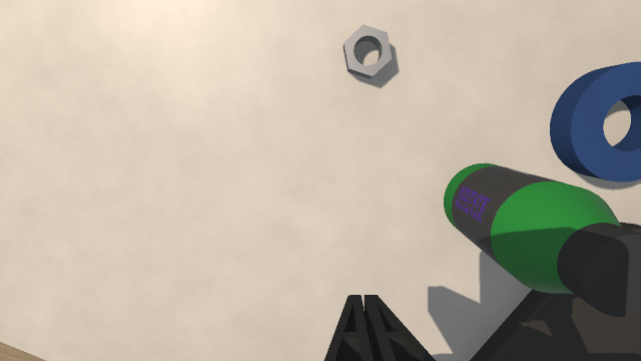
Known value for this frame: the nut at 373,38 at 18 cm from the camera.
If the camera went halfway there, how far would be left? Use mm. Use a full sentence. It works out to 90 mm.
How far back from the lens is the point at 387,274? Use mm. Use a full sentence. The depth of the point at 387,274 is 213 mm.
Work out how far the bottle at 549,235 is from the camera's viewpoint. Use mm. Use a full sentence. The z-distance from the camera to the bottle at 549,235 is 120 mm.
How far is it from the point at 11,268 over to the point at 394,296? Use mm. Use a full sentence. A string stretched from the point at 11,268 to the point at 394,296 would measure 252 mm.
